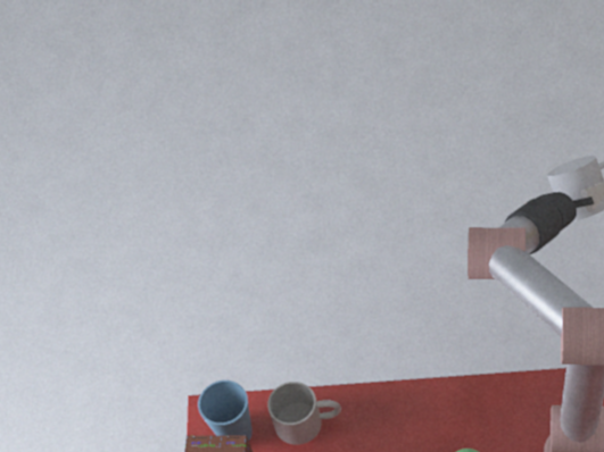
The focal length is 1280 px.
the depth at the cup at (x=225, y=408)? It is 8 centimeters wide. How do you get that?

Real size = 8.0 cm (from the question)
Edges: (201, 415), (249, 408)
Size in the image = sqrt((249 - 201)^2 + (415 - 408)^2) = 49 px
Distance from the camera = focal length * real size / size in the image = 1280 * 8.0 / 49 = 209.0 cm
